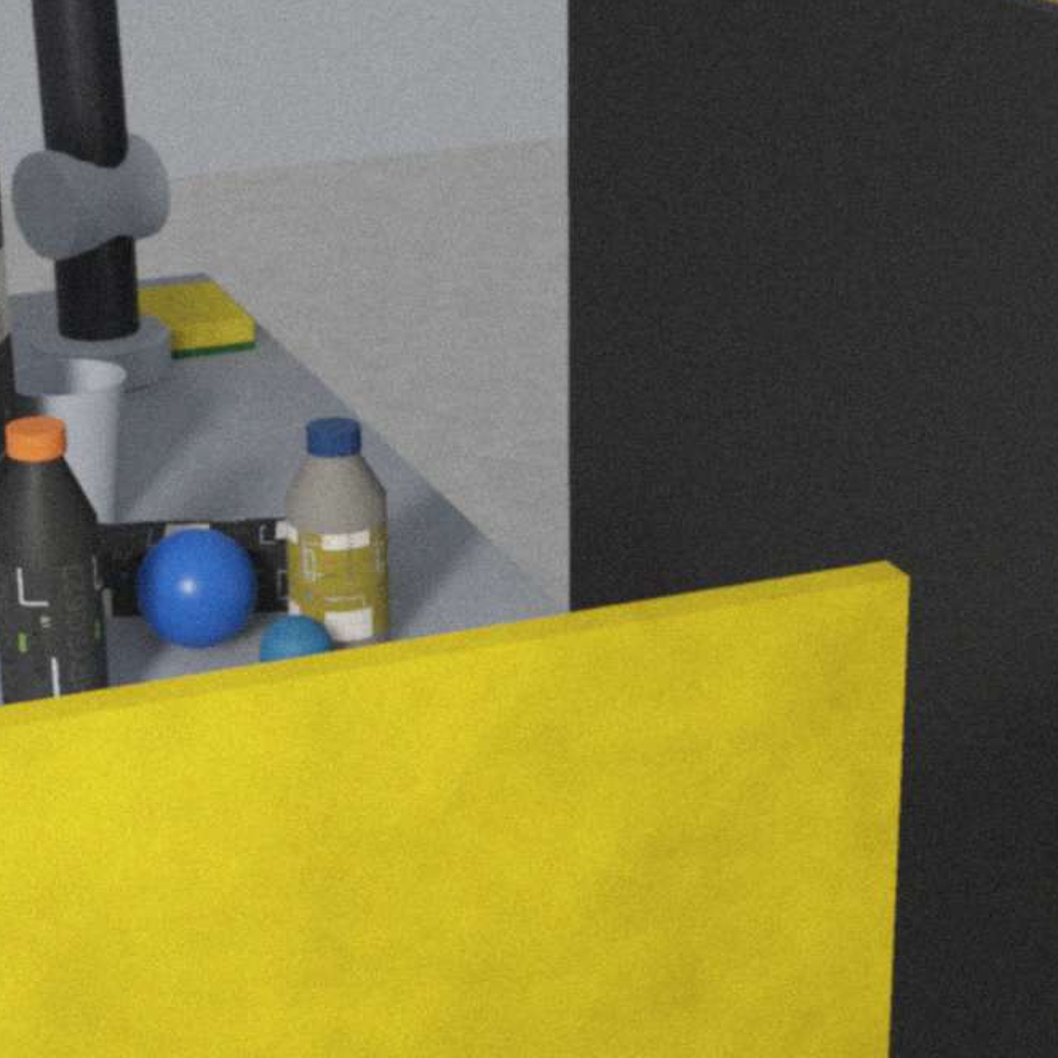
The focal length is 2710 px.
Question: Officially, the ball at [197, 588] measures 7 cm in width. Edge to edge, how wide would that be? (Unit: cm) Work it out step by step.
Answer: Physical size = 7.0 cm (your figure)
No estimate is needed, so the answer is 7.0 cm.
